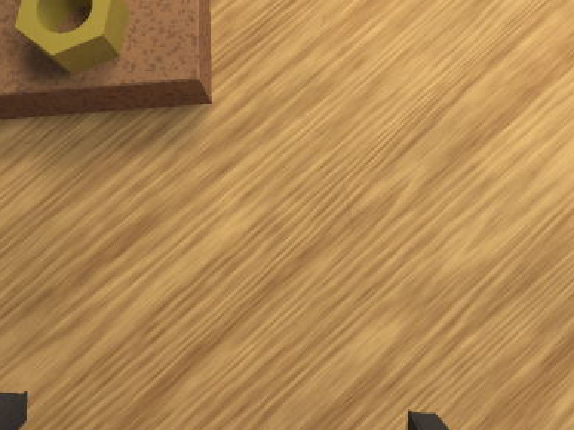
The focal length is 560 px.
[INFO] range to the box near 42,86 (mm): 239
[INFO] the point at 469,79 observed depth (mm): 259
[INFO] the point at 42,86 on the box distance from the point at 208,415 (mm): 158
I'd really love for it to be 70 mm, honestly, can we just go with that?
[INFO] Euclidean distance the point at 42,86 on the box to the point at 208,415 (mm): 158
